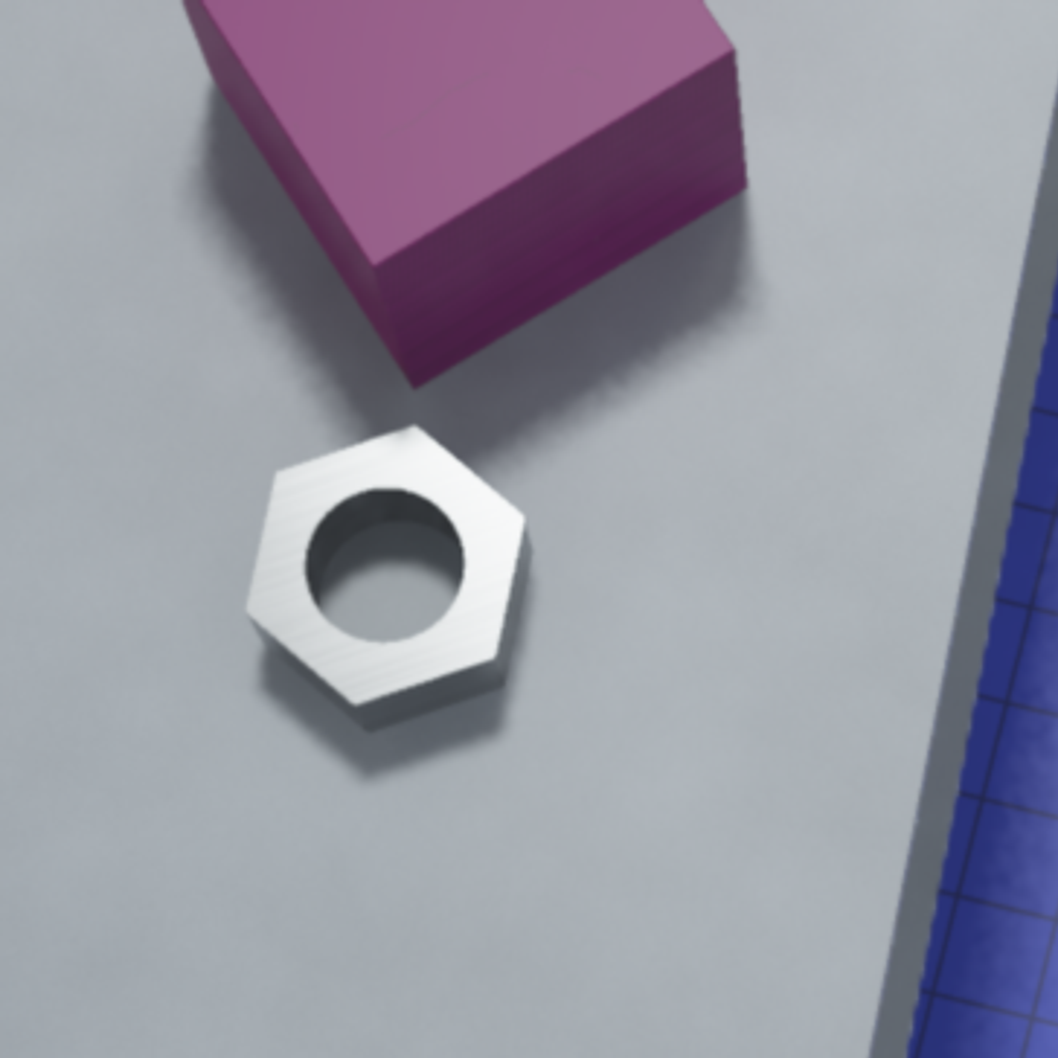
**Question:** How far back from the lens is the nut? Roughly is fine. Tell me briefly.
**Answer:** The camera sees the nut at a depth of 75 centimeters.

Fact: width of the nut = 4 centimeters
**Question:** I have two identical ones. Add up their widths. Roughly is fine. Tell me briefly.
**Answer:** It works out to 8 centimeters.

